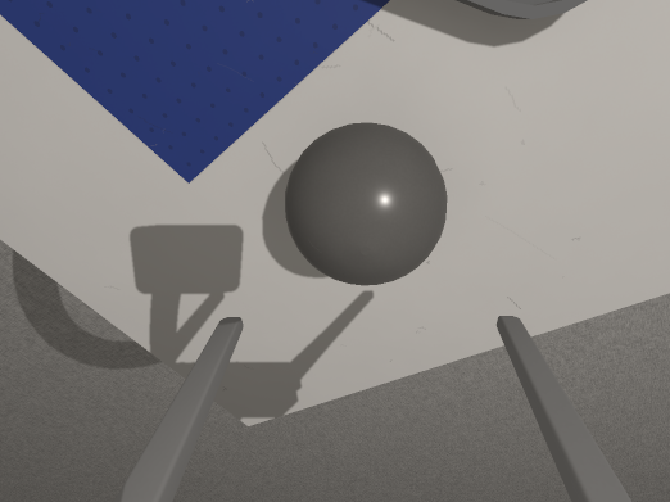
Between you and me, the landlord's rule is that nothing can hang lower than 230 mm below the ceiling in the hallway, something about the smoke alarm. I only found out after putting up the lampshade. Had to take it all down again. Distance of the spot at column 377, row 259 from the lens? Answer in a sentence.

Along the camera's viewing axis, the spot at column 377, row 259 is 109 mm out.

